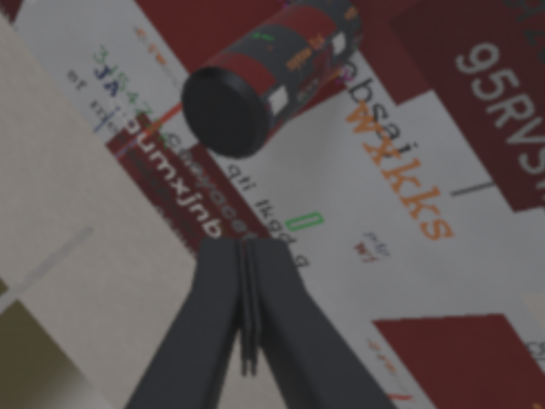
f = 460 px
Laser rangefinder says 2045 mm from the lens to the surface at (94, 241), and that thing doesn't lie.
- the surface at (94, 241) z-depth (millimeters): 2045
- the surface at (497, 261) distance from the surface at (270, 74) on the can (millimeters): 204
